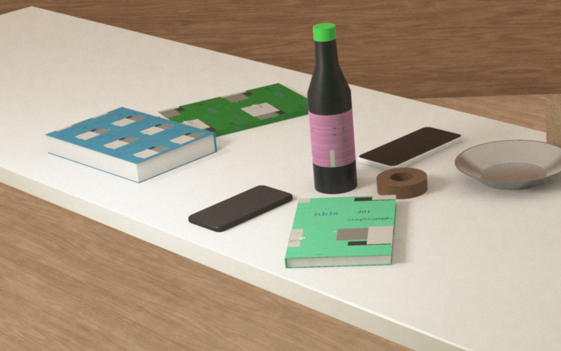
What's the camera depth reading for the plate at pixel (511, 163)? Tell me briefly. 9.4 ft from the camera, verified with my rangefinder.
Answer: Based on your figure, 9.4 ft.
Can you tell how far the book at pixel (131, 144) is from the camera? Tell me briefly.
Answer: 10 ft.
